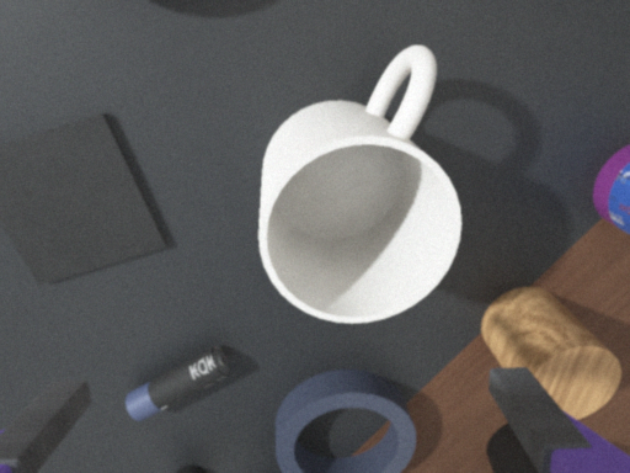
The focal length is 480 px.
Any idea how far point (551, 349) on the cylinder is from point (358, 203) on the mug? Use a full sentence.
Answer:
The segment joining point (551, 349) on the cylinder and point (358, 203) on the mug has a length of 138 mm.
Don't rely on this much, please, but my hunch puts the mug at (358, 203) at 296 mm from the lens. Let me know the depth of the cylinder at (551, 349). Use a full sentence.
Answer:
The camera is separated from the cylinder at (551, 349) by 272 mm.
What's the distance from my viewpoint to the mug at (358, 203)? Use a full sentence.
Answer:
The camera is separated from the mug at (358, 203) by 286 mm.
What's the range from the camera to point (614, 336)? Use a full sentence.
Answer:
The camera is separated from point (614, 336) by 351 mm.
